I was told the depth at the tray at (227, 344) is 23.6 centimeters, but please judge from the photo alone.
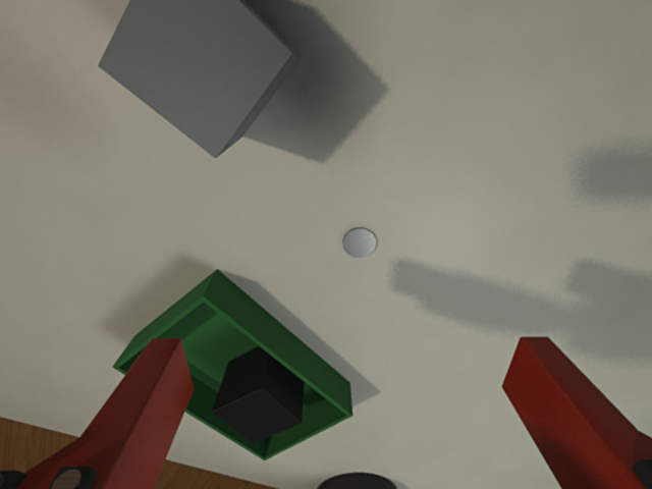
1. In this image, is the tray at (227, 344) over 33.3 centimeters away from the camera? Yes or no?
no
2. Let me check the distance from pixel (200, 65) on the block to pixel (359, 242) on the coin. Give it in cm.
12.6
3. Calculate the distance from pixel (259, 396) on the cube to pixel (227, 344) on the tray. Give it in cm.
5.3
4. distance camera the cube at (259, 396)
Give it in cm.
20.5
